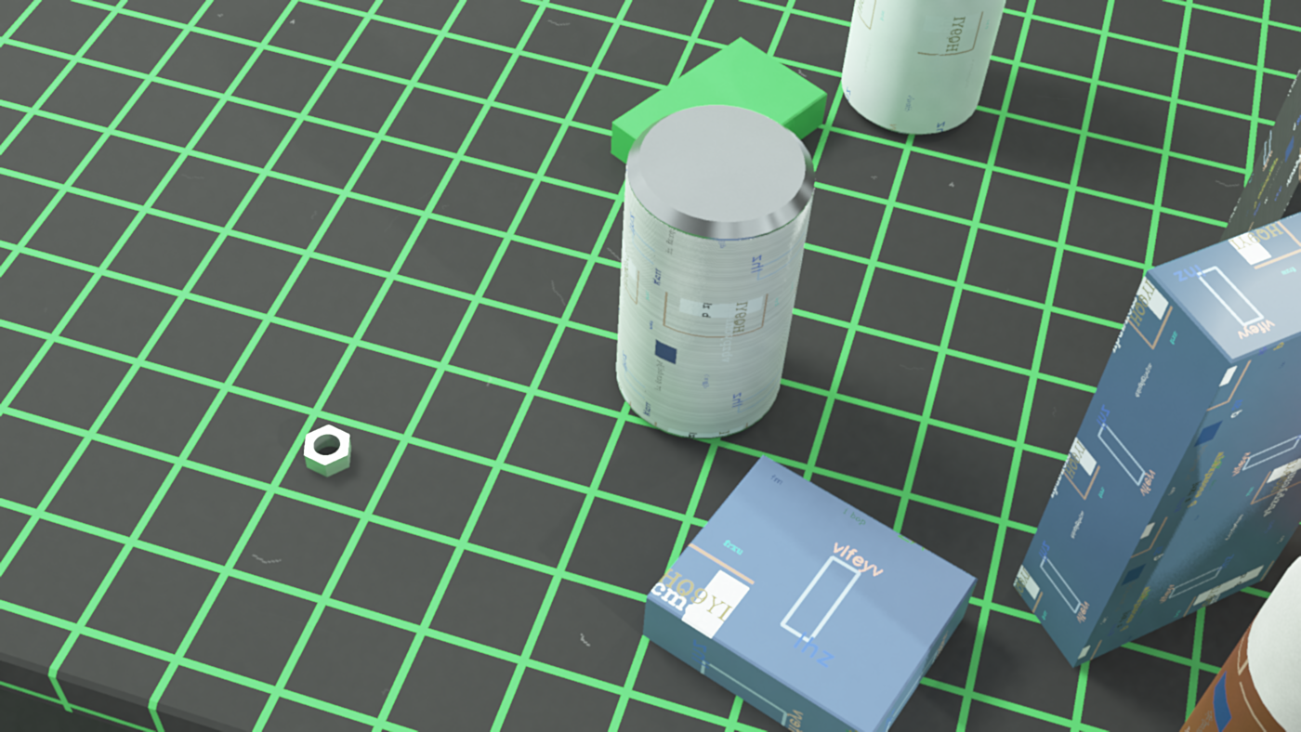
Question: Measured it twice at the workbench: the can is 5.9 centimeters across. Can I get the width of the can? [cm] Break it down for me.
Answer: Actual size = 5.9 cm (given)
No estimate is needed, so the answer is 5.9 cm.
